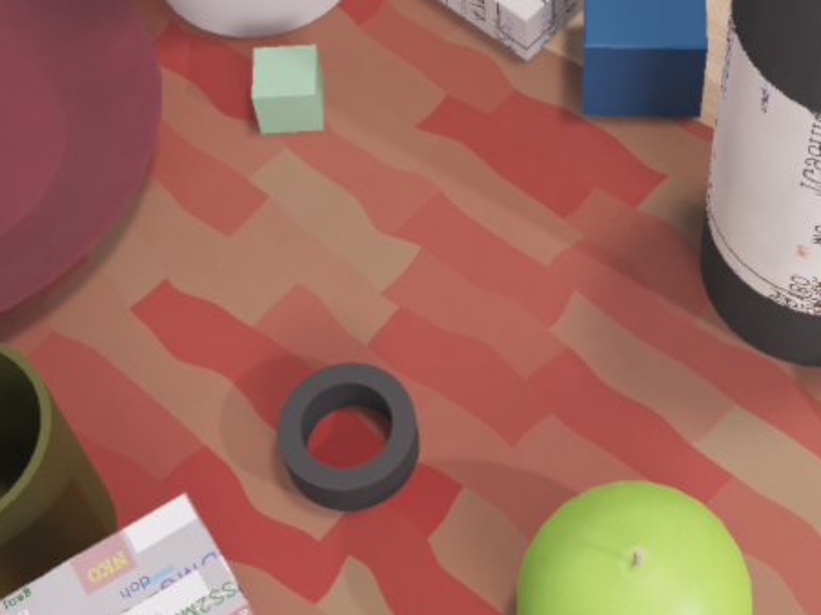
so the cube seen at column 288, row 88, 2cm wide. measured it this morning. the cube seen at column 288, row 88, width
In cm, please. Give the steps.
Actual span = 2.0 cm (as stated)
So the width is 2.0 cm.
